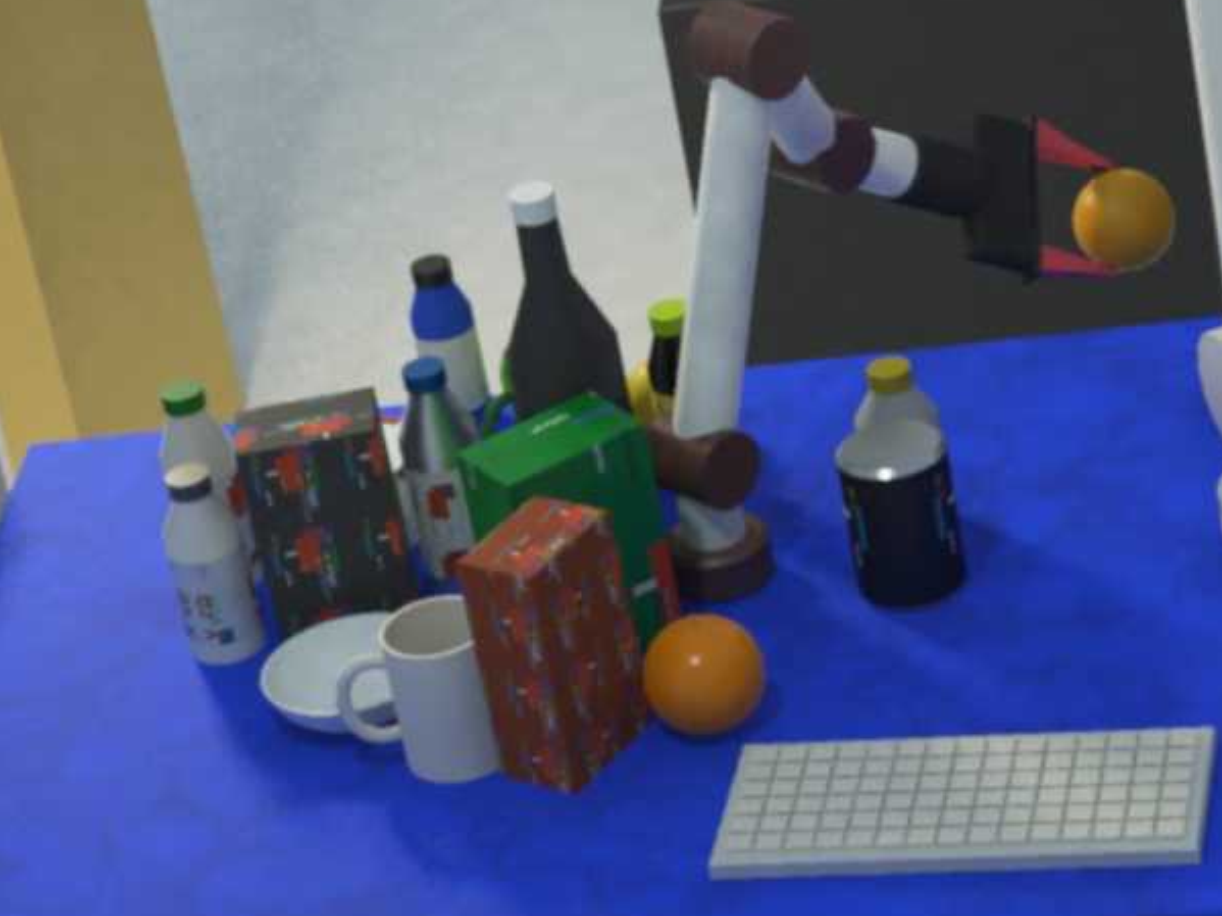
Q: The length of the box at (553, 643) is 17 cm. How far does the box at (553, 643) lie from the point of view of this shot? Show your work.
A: Physical size ≈ 17.0 cm (your figure)
Endpoints: (525, 504), (583, 786)
Size in pixels = √((583 - 525)² + (786 - 504)²) = 288 px
Focal length ≈ 4590 px
Distance = focal length · physical size / size in pixels = 4590 · 17.0 / 288 = 270.9 cm
